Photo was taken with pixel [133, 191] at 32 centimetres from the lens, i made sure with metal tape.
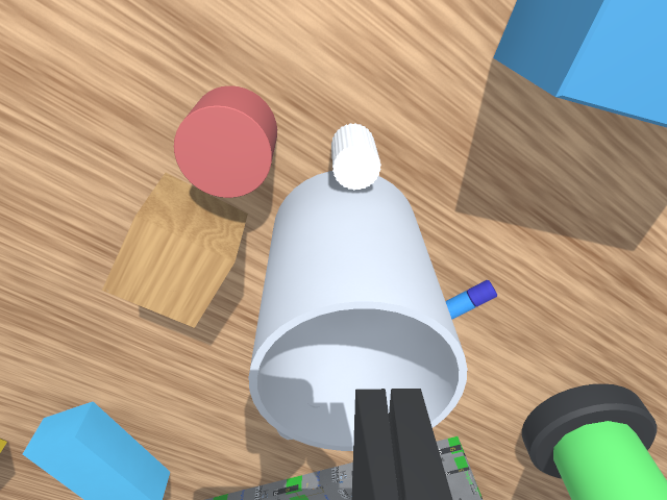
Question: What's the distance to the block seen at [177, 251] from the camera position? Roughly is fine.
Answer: 27 centimetres.

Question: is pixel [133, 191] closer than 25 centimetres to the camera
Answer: No.

